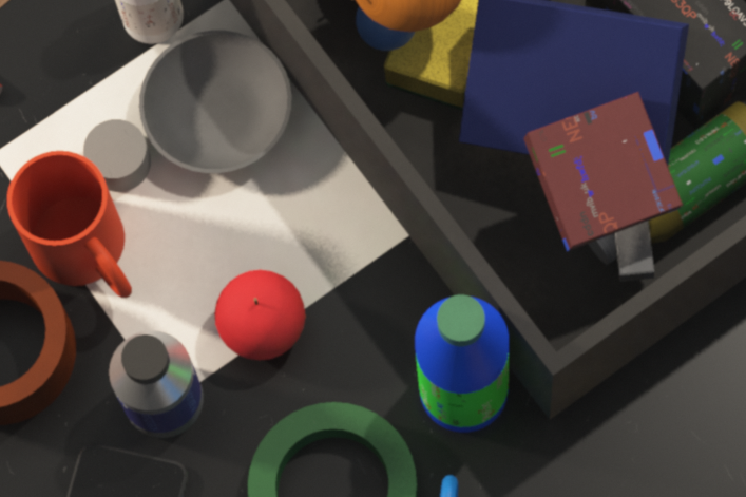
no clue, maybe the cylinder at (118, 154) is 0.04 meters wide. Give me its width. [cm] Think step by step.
Depth ≈ 193.7 cm
Edge pixels: (98, 168), (143, 136)
Apparent span = sqrt((143 - 98)^2 + (168 - 136)^2) = 55 px
Focal length ≈ 2790 px
True span = depth * apparent span / focal length = 193.7 * 55 / 2790 = 3.8 cm
